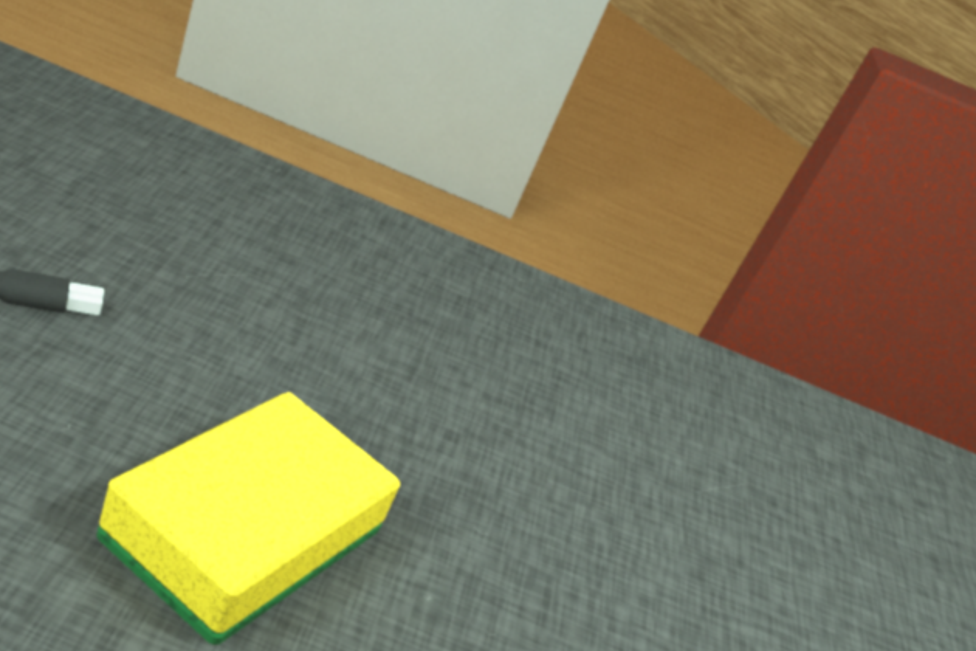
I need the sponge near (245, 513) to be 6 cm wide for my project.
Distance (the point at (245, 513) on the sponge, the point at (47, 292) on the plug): 16 cm
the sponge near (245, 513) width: 7 cm
